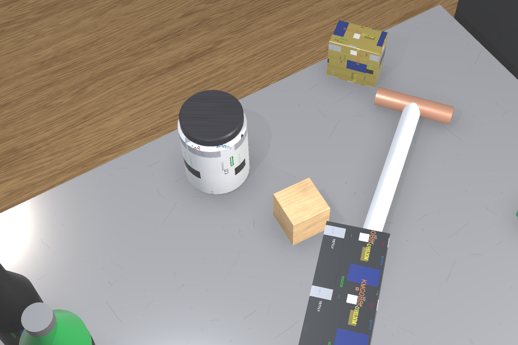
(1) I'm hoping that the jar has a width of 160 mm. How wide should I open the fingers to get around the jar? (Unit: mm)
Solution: Something like 85 mm.
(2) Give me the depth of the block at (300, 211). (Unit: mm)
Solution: The depth is 965 mm.
